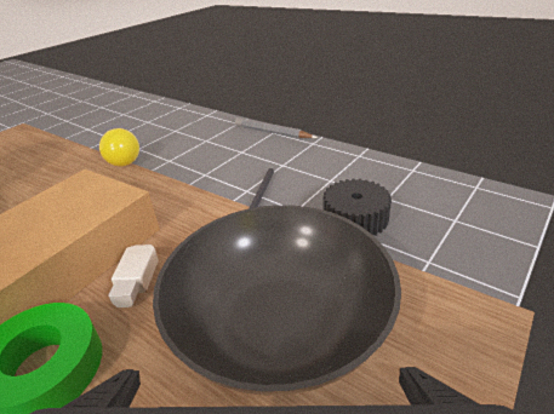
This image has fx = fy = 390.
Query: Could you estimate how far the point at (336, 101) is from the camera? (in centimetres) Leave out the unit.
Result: 233.3
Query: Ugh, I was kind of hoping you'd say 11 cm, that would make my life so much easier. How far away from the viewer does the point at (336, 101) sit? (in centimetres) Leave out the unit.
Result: 233.3
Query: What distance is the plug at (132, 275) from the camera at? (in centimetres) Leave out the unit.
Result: 26.1
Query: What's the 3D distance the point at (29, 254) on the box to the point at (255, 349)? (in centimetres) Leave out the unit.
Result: 15.6
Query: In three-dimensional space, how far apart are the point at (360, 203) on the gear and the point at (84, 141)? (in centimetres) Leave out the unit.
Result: 36.2
